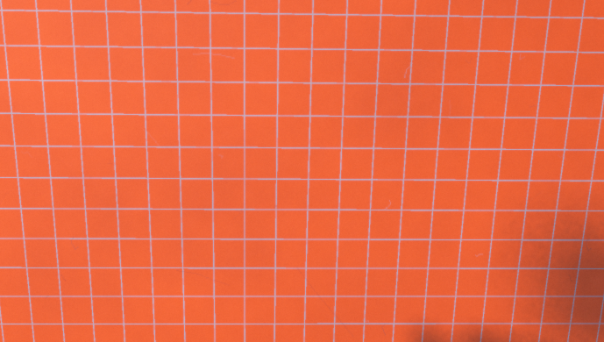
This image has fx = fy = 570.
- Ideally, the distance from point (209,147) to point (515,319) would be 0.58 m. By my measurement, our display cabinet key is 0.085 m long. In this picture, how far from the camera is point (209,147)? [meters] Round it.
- 0.22 m
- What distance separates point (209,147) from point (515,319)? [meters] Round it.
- 0.15 m
